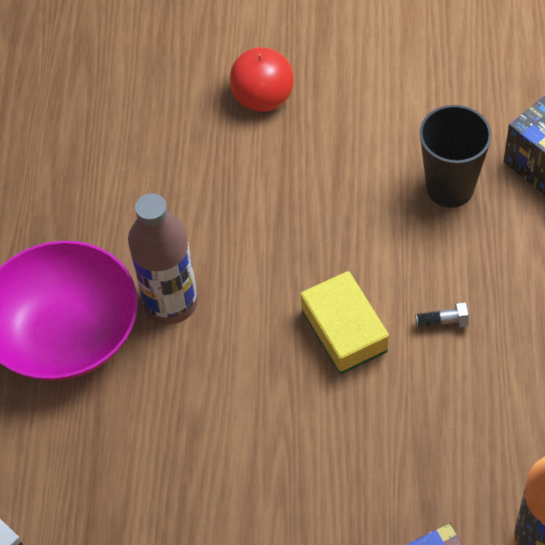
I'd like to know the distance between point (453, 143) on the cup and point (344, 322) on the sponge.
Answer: 0.8 feet
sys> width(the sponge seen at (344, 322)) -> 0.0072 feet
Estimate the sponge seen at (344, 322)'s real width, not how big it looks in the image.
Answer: Roughly 0.2 feet. The 0.0072 feet figure must have the wrong number or unit.
